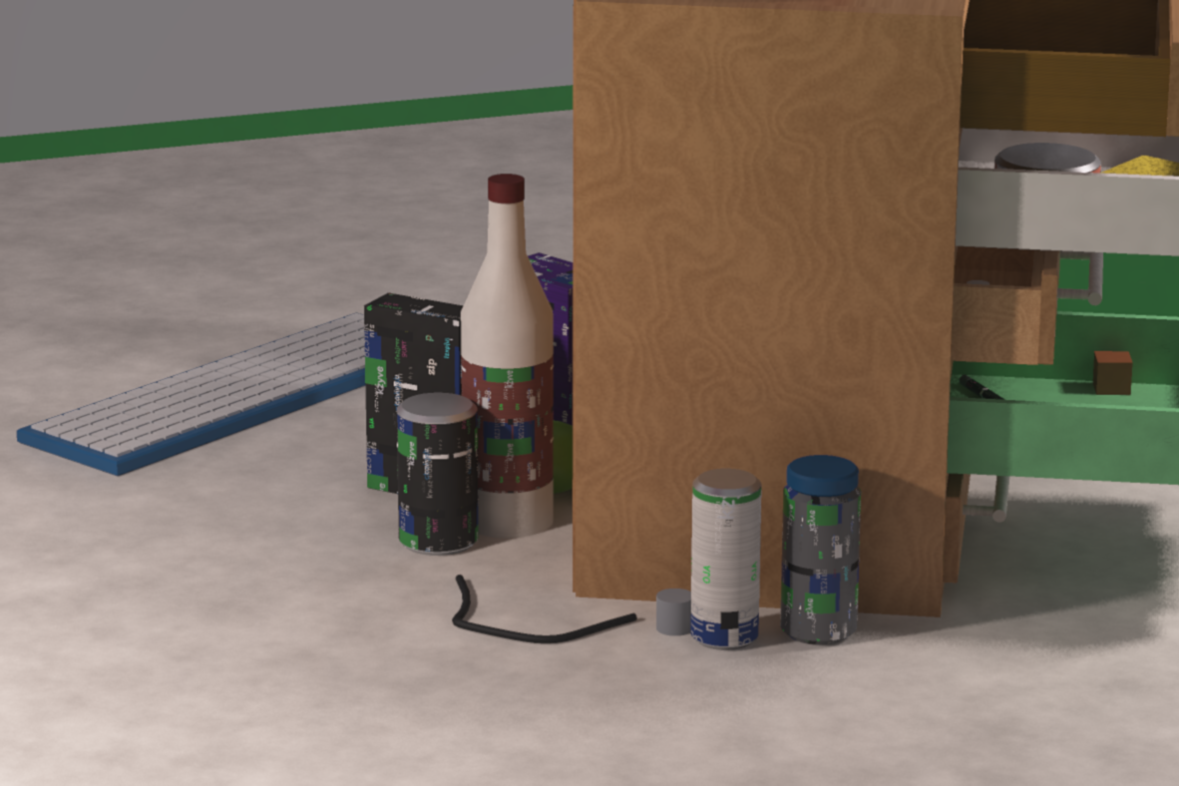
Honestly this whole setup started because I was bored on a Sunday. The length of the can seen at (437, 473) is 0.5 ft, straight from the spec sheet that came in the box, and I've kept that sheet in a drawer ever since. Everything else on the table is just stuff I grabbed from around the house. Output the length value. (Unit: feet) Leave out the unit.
0.5
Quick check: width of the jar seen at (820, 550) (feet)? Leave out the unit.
0.2
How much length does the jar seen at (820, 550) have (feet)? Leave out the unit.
0.6
